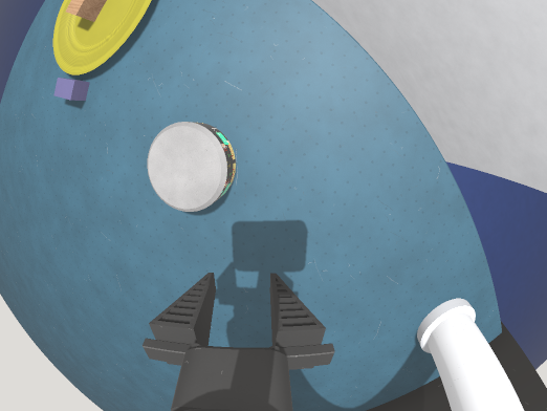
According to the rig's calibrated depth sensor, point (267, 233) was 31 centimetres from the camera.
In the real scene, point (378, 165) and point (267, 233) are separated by 16 centimetres, point to point.
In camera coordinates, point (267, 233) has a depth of 31 centimetres.
